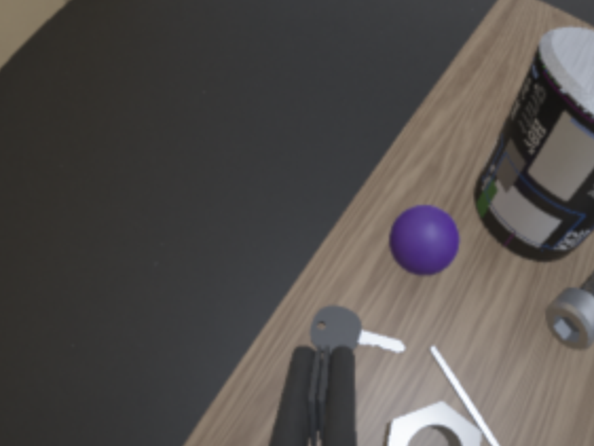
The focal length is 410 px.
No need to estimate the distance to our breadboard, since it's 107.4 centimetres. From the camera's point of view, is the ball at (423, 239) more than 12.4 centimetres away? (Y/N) Y
